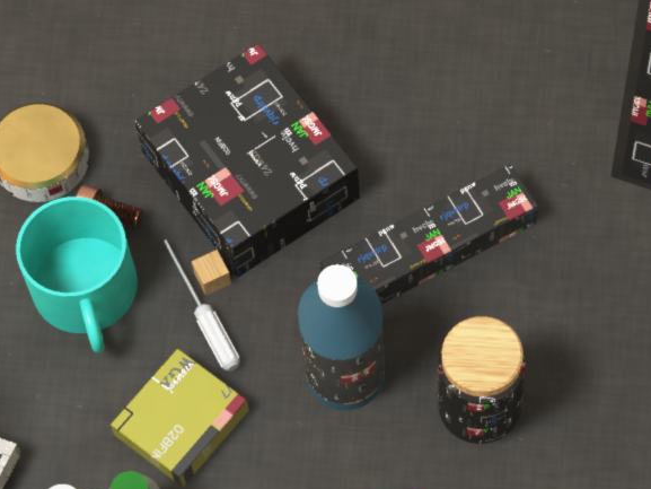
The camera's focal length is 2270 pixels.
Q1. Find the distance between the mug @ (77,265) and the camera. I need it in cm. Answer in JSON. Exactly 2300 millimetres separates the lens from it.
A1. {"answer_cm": 230}

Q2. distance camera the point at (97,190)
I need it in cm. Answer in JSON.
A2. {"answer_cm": 230}

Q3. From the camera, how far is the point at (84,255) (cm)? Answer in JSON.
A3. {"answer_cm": 230}

